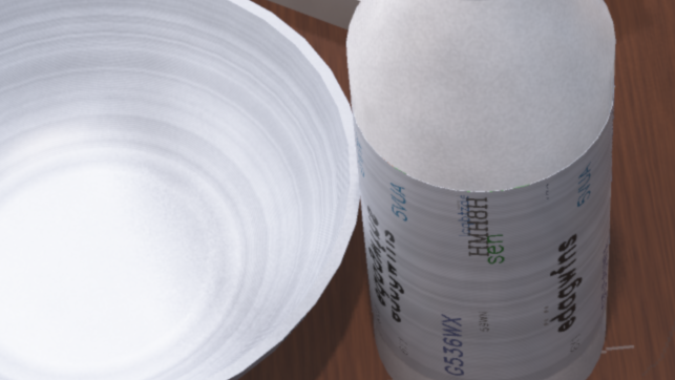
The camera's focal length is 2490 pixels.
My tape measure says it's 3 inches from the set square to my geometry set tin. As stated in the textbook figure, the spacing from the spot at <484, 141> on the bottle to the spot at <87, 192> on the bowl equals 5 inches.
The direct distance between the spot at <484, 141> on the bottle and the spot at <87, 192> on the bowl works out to 5 inches.
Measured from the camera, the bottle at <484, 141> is 16 inches away.
